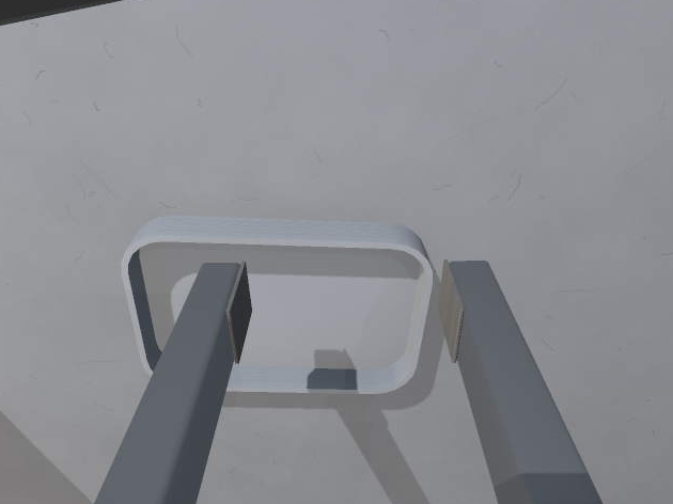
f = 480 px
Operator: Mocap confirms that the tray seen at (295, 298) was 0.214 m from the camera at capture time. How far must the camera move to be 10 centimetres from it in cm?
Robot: 11.4
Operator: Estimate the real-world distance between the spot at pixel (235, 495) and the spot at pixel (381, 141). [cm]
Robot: 23.9
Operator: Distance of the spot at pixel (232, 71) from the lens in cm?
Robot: 16.5
